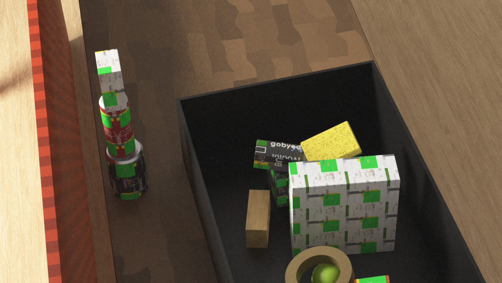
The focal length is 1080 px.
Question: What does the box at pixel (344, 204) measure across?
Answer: 0.19 m

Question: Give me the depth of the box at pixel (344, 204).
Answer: 1.91 m

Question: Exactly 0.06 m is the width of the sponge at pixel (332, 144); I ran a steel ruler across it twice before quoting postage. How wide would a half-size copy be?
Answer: 0.03 m

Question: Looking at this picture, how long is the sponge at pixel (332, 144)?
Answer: 0.1 m

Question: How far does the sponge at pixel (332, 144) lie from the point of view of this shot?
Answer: 2.06 m

